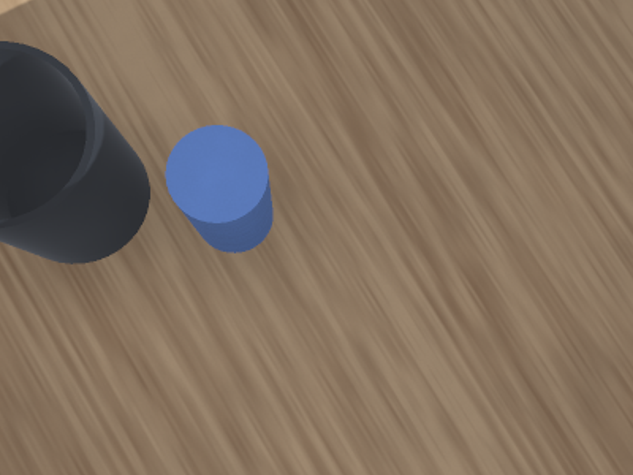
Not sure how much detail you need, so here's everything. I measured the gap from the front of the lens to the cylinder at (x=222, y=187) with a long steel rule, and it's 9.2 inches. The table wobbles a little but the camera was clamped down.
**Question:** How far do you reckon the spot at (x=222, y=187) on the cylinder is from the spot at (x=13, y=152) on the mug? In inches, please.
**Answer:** 5 inches

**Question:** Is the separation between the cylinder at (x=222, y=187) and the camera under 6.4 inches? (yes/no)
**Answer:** No

